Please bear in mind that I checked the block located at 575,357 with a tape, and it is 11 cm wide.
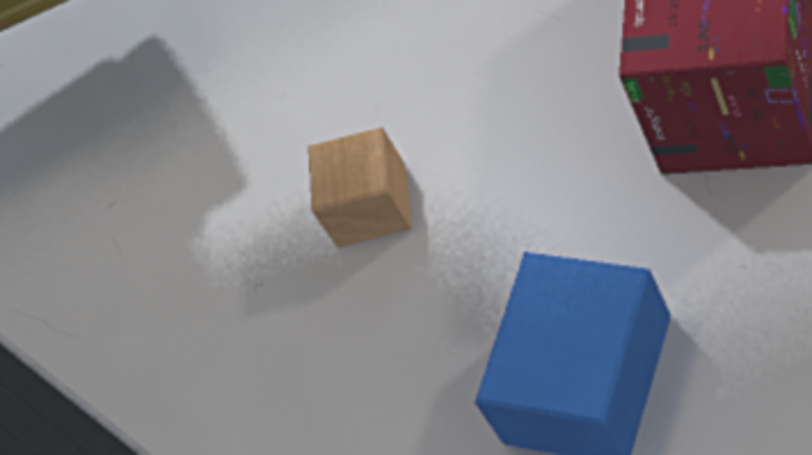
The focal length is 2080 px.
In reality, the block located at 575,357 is 11 cm wide.
